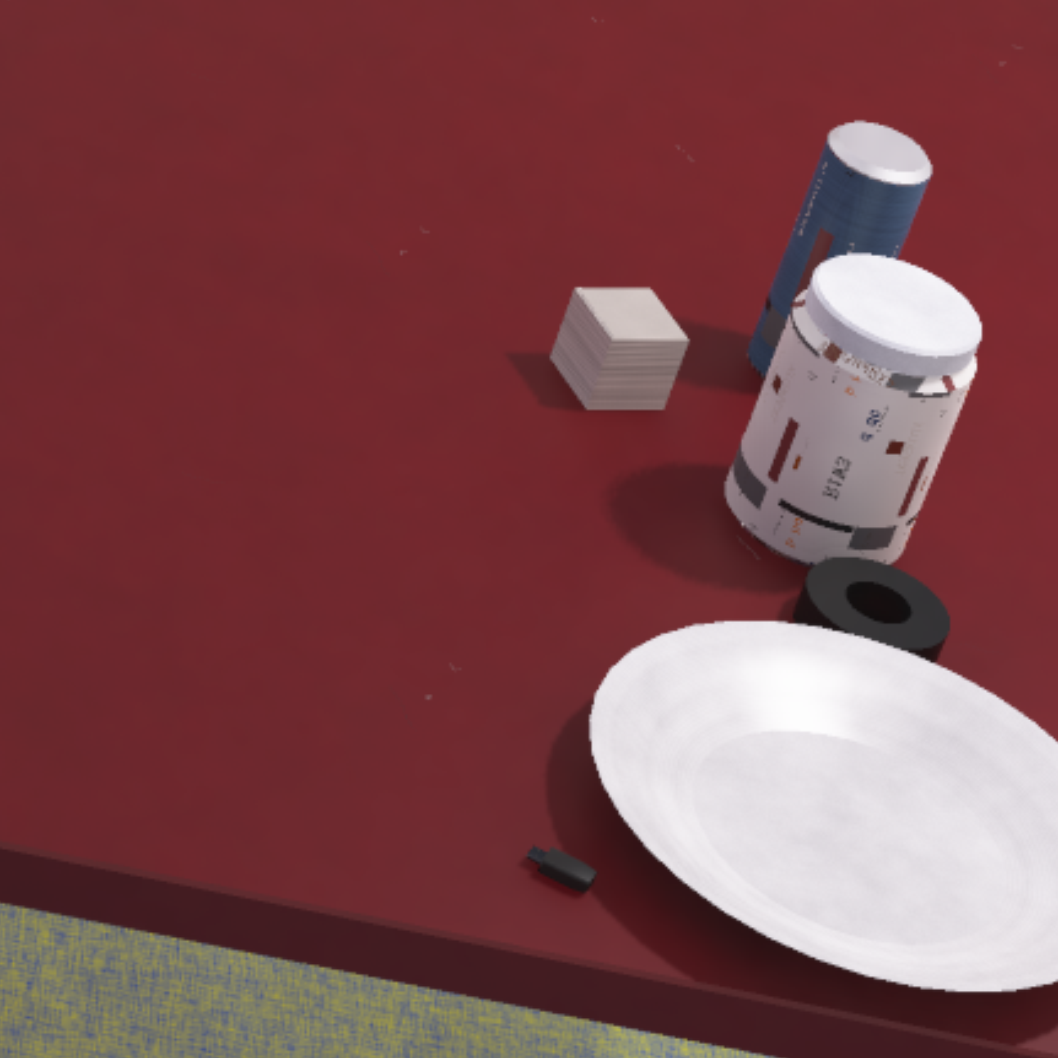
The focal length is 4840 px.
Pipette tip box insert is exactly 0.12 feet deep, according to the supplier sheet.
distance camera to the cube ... 7.5 feet
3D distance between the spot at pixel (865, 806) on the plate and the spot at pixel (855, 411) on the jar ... 0.7 feet
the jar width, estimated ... 0.3 feet
